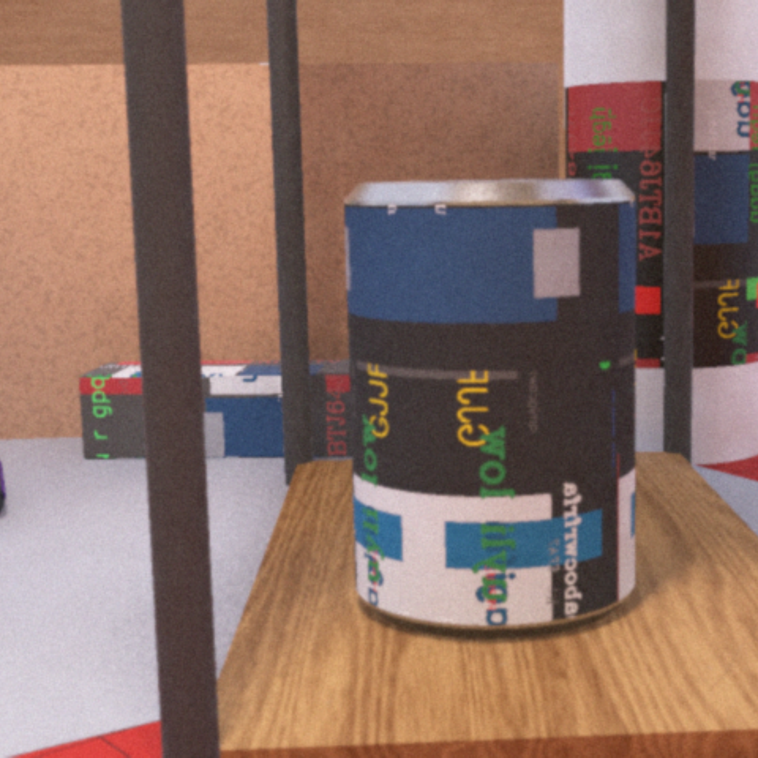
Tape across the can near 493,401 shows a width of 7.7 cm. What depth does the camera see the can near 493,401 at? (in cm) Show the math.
Real size: about 7.7 cm (from the question)
Endpoints: (351, 409), (634, 409)
Size in pixels = 634 - 351 = 283 px
Focal length: about 1360 px
Distance = focal length * real size / size in pixels = 1360 * 7.7 / 283 = 37.0 cm
